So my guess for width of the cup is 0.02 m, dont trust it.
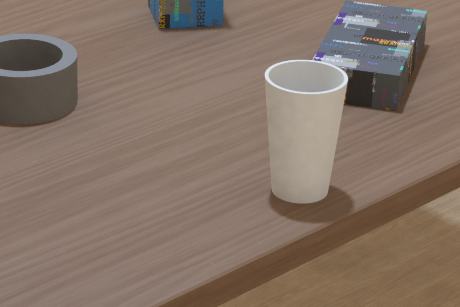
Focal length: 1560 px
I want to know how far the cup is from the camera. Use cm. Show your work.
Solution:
Physical size ≈ 5.9 cm
Edges: (268, 131), (338, 131)
Size in the image = 338 − 268 = 70 px
Distance = focal length × physical size / size in the image = 1560 × 5.9 / 70 = 131.5 cm
